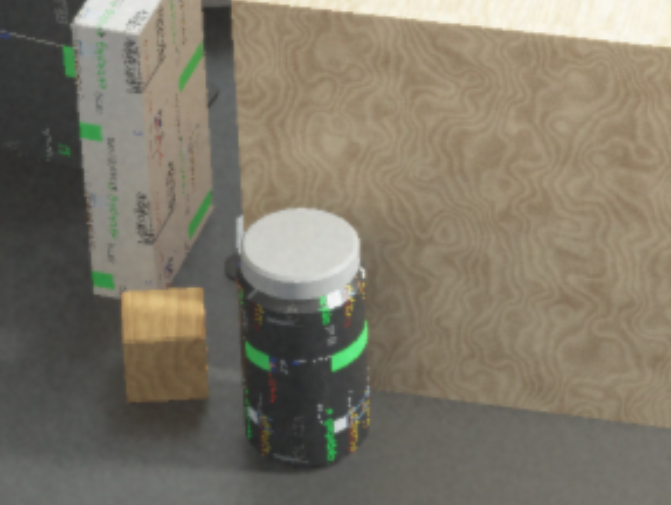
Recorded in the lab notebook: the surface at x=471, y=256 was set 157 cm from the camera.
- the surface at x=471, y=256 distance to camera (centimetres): 157
